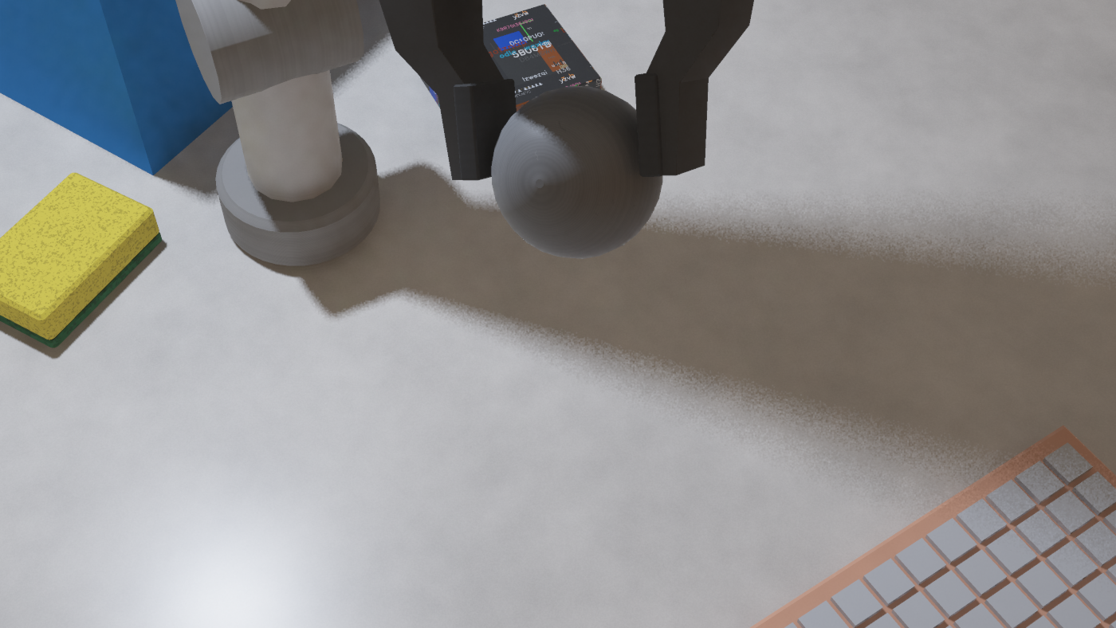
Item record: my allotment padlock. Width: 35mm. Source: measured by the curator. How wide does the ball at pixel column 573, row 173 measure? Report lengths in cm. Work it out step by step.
Distance from the camera ≈ 31.7 cm
Opposite edges: (497, 204), (637, 147)
Size in pixels = √((637 − 497)² + (204 − 147)²) = 151 px
Focal length ≈ 1320 px
Physical size = distance from the camera × size in pixels ÷ focal length = 31.7 × 151 ÷ 1320 = 3.6 cm
